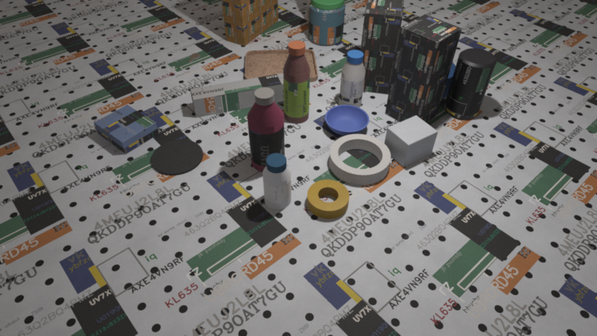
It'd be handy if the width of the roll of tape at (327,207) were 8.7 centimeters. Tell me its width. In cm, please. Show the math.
Distance ≈ 67.5 cm
Edge pixels: (307, 199), (349, 199)
Apparent size = 349 - 307 = 42 px
Focal length ≈ 440 px
True size = distance × apparent size / focal length = 67.5 × 42 / 440 = 6.4 cm
